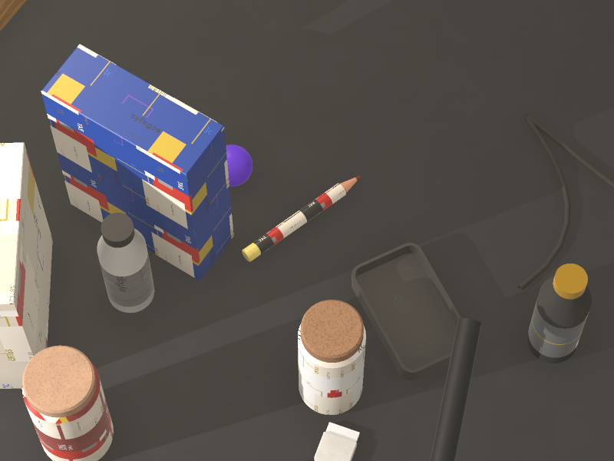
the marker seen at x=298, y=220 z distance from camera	181 cm
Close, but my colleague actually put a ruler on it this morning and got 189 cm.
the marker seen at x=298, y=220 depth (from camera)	189 cm
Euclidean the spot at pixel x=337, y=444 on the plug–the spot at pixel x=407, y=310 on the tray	17 cm
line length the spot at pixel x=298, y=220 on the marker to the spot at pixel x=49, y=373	35 cm
